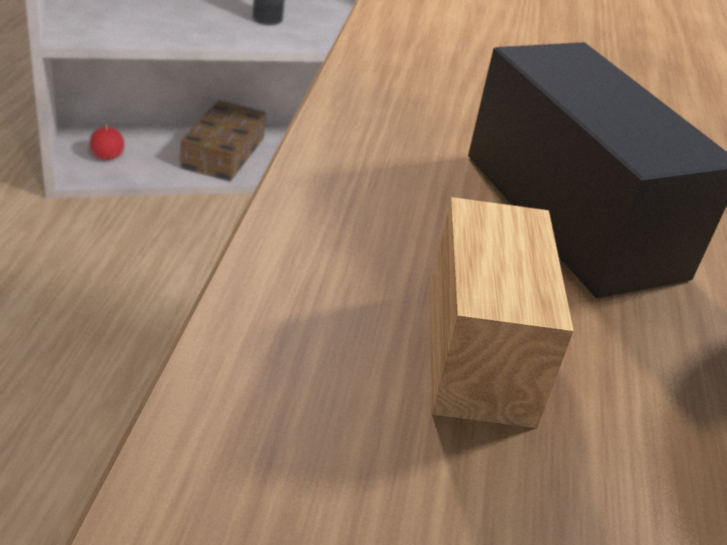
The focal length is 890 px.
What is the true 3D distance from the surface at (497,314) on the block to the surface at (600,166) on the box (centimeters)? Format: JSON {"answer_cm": 7.9}
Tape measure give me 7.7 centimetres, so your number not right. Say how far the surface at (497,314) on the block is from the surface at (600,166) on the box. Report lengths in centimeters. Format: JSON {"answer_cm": 7.7}
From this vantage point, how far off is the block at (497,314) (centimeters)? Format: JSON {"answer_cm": 20.7}
